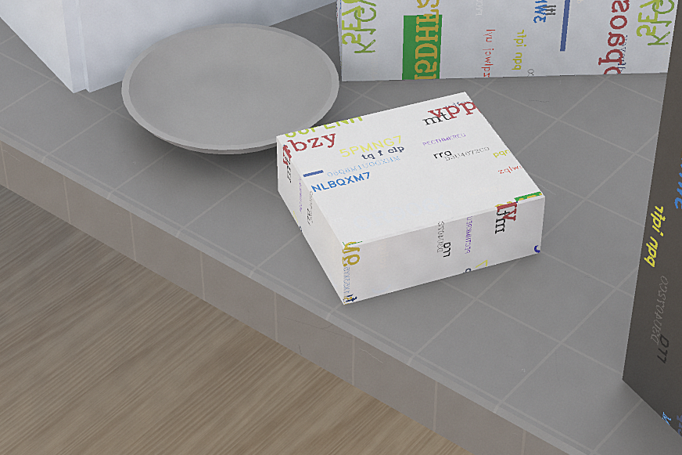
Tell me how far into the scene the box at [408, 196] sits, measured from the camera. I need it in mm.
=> 640 mm
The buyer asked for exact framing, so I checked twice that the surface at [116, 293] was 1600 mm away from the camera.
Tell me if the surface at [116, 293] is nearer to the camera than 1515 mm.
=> nope
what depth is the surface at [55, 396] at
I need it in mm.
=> 1498 mm
